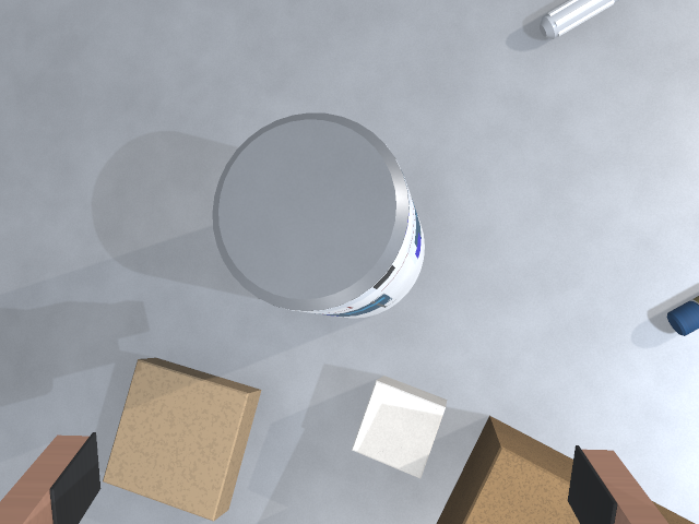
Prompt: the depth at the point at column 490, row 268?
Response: 31.6 cm

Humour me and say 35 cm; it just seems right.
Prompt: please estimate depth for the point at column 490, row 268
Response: 31.6 cm

